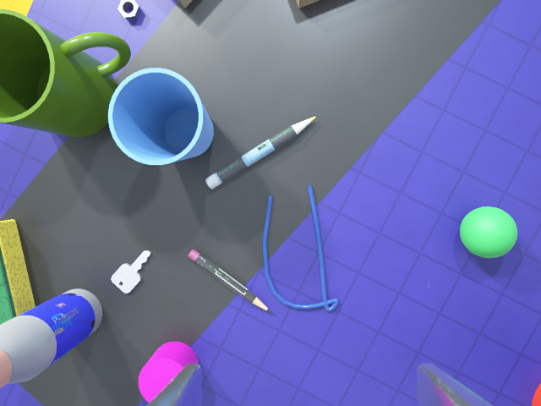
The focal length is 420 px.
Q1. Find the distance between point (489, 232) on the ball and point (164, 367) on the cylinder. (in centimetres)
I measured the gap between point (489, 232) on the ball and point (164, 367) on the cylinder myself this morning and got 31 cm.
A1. 31 cm

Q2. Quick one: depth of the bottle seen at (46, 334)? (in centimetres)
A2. approx. 33.3 cm

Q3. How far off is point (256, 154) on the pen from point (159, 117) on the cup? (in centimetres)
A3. approx. 9.6 cm

